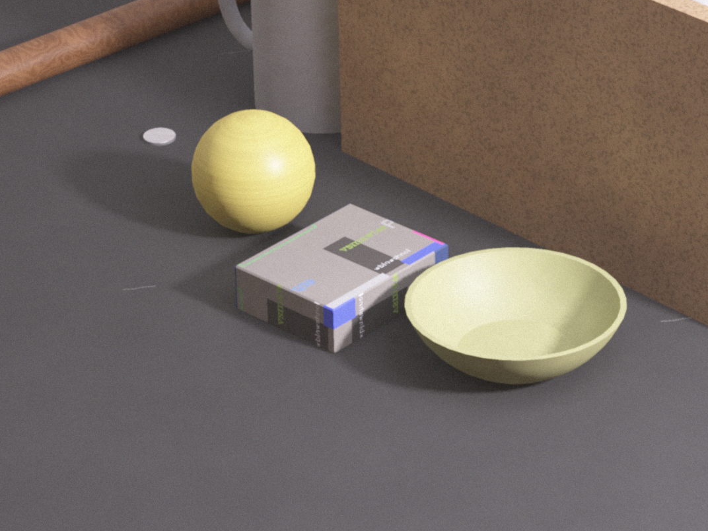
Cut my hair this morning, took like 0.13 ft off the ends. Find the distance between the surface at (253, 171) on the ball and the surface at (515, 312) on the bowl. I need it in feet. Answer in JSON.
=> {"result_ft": 0.5}
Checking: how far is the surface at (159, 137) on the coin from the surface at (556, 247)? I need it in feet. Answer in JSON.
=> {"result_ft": 0.9}
